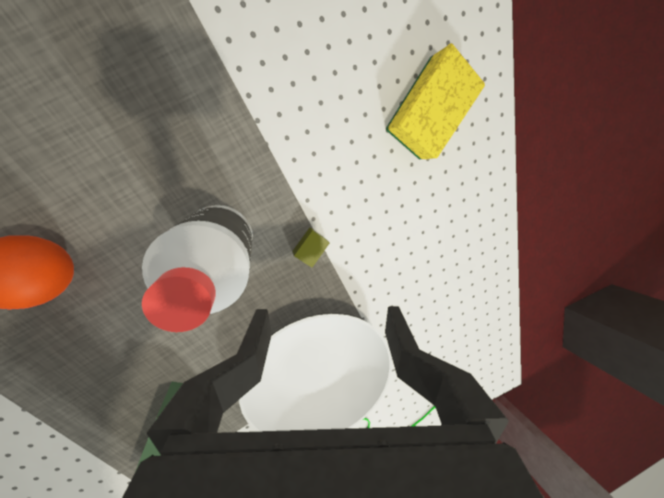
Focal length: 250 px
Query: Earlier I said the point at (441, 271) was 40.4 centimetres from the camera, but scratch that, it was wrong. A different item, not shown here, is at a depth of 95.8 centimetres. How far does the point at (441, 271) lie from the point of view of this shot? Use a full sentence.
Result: Seen from the camera, the point at (441, 271) lies at a depth of 34.5 centimetres.
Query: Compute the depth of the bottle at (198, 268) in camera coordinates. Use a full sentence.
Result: The distance between the lens and the bottle at (198, 268) is 13.7 centimetres.
